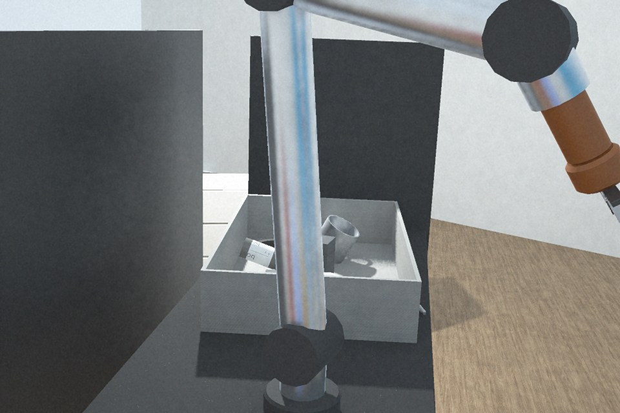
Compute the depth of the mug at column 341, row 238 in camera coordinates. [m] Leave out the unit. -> 1.651
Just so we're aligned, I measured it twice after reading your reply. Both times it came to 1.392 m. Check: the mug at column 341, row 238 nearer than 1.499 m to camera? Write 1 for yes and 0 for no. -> 1
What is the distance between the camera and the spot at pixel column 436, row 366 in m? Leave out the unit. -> 2.355
